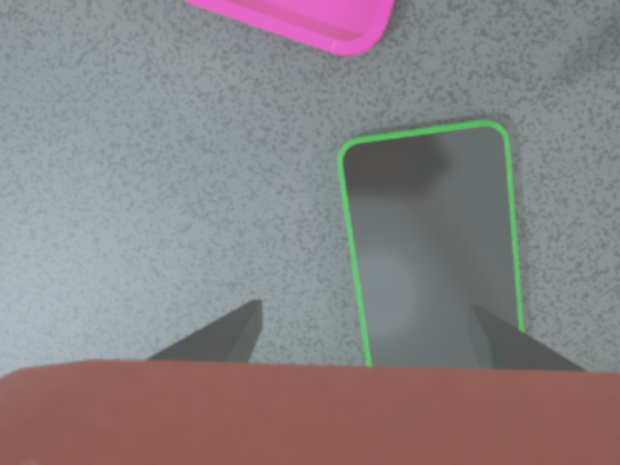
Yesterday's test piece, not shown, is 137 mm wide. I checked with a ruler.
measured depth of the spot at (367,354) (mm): 265
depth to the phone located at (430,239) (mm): 248
